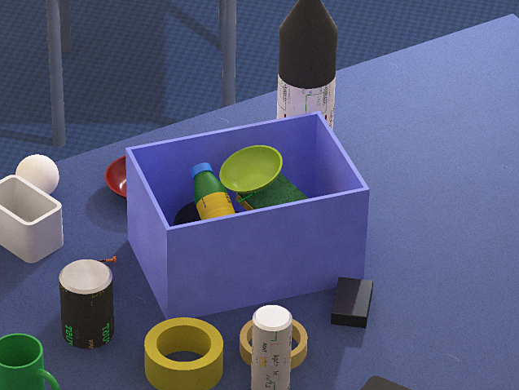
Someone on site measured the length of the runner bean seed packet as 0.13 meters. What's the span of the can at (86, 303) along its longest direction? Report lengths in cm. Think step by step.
Distance from the camera ≈ 292.0 cm
Endpoints: (85, 259), (88, 348)
Apparent size = √((88 − 85)² + (348 − 259)²) = 89 px
Focal length ≈ 2090 px
Real size = distance from the camera × apparent size ÷ focal length = 292.0 × 89 ÷ 2090 = 12.4 cm
